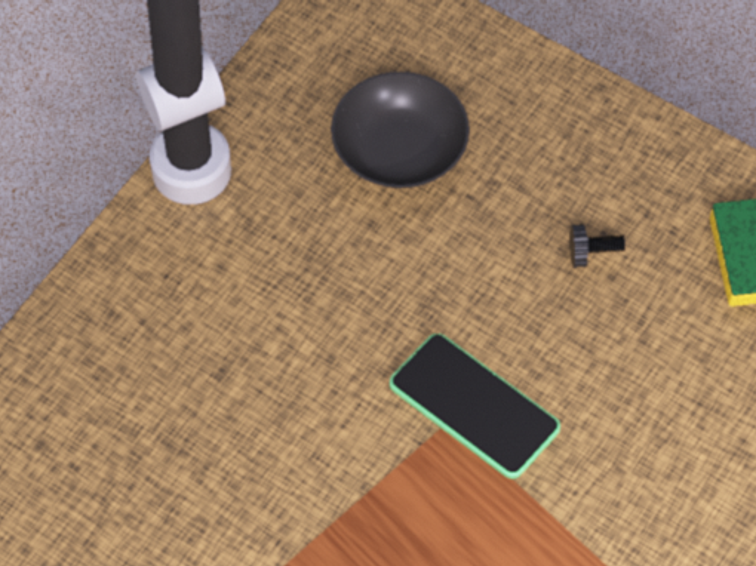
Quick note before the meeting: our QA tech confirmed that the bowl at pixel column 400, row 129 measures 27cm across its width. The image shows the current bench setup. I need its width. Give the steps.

Physical span = 27.0 cm (your figure)
So the width is 27.0 cm.
